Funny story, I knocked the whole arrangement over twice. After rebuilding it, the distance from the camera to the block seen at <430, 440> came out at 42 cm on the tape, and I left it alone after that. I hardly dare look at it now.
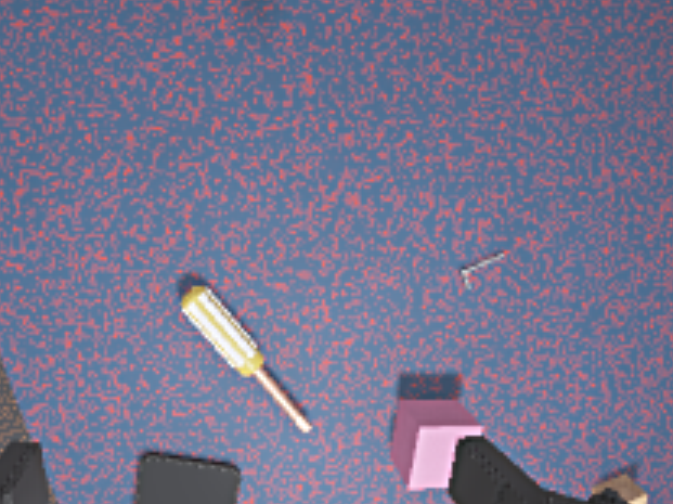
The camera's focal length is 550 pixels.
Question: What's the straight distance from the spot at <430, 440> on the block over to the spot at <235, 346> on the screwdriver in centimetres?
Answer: 17.3 cm

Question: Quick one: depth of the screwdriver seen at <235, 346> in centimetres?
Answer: 41.2 cm

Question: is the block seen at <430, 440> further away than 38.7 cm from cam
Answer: Yes

